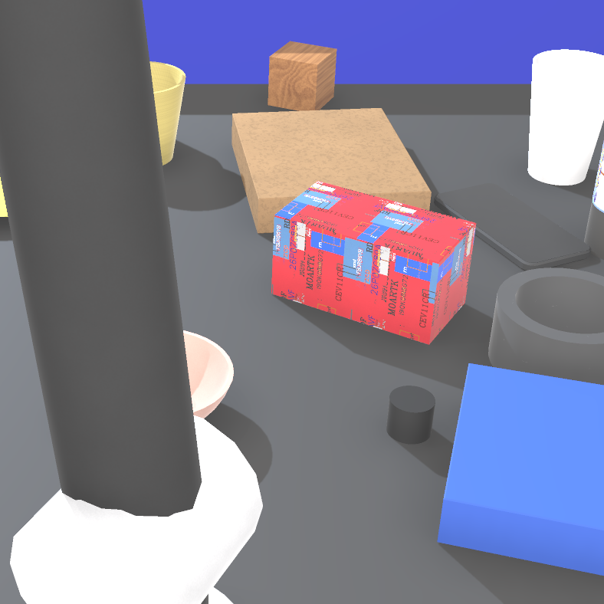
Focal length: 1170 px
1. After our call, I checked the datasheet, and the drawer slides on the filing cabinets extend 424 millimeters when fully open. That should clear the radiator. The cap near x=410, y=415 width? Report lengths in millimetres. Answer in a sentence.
In reality, the cap near x=410, y=415 is 28 millimeters wide.
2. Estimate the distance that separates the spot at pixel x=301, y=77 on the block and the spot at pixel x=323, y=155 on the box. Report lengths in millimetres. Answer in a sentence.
The segment joining the spot at pixel x=301, y=77 on the block and the spot at pixel x=323, y=155 on the box has a length of 185 millimeters.
